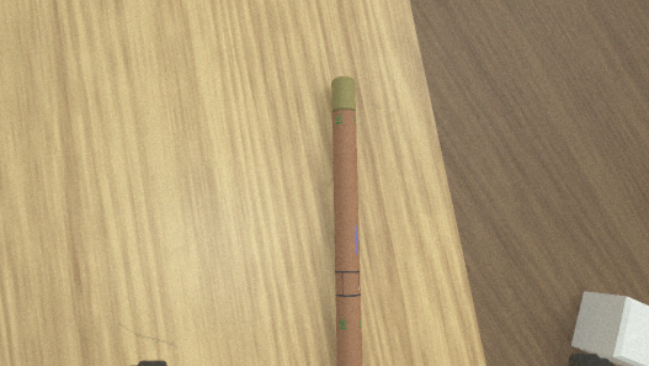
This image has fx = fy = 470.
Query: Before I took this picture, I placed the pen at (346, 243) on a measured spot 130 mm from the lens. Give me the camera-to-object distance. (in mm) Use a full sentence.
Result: Seen from the camera, the pen at (346, 243) lies at a depth of 130 mm.
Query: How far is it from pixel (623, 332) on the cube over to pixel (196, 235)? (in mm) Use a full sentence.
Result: In the real scene, pixel (623, 332) on the cube and pixel (196, 235) are separated by 125 mm, point to point.
